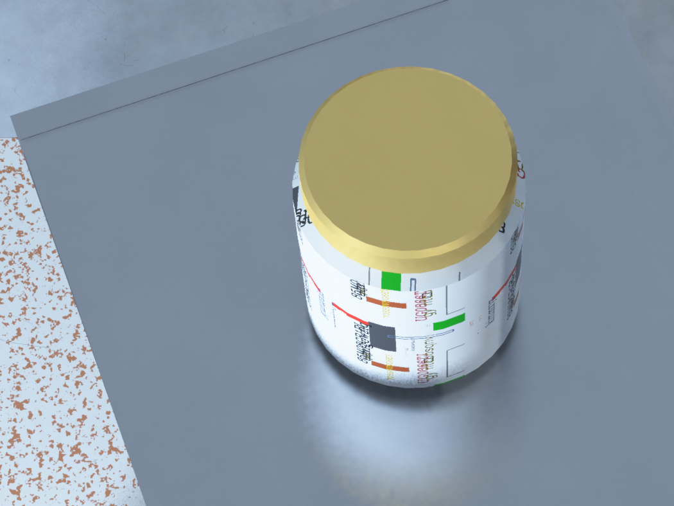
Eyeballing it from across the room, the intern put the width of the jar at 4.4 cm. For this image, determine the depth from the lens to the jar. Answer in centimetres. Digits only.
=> 74.9
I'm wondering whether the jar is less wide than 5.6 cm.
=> No.
